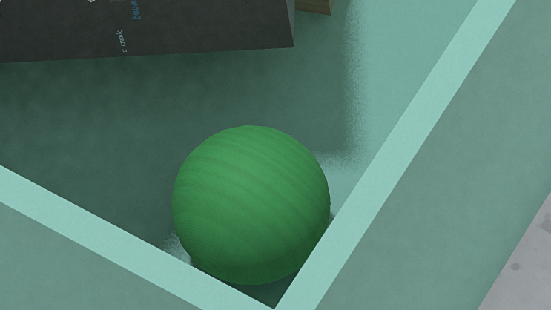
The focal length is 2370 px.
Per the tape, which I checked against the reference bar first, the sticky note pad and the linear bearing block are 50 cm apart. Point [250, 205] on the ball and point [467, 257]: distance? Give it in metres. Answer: The direct distance between point [250, 205] on the ball and point [467, 257] works out to 0.054 m.
